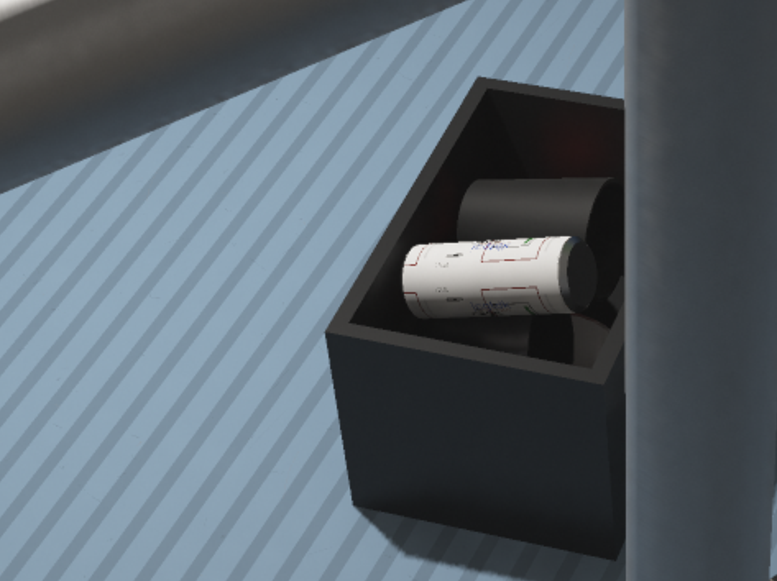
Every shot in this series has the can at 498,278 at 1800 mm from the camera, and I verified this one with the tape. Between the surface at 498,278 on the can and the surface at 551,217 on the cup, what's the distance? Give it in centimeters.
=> 9
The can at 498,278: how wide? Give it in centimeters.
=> 5
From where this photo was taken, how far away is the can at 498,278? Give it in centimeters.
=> 180
